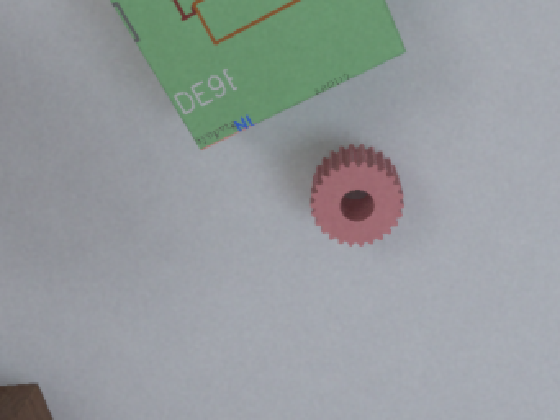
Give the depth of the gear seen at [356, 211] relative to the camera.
216 mm

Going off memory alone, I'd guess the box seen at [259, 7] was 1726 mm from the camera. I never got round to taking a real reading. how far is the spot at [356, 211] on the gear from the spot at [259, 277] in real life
53 mm

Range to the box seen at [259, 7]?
168 mm

